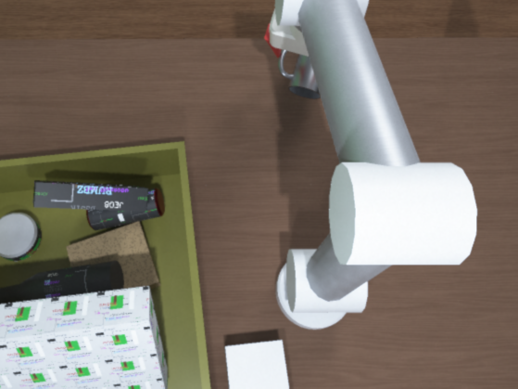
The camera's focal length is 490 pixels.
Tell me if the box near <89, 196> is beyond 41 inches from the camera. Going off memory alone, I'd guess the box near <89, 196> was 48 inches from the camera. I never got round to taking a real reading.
No
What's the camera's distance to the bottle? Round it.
The camera sees the bottle at a depth of 32 inches.
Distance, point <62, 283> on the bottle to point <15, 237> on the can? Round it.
The direct distance between point <62, 283> on the bottle and point <15, 237> on the can works out to 6 inches.
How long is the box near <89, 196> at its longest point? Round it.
The span of the box near <89, 196> along its longest direction is 7 inches.
